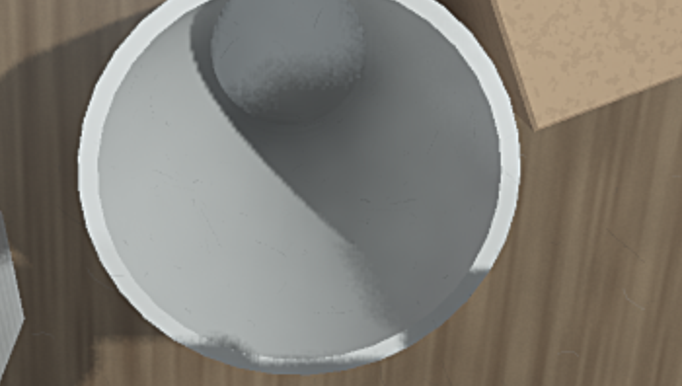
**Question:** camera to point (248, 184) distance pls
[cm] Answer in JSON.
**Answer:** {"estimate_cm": 19.9}

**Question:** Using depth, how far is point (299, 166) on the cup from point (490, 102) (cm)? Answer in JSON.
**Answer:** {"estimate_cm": 8.9}

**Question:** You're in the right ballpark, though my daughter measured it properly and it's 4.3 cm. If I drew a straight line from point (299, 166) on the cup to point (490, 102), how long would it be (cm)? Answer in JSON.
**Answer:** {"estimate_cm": 4.3}

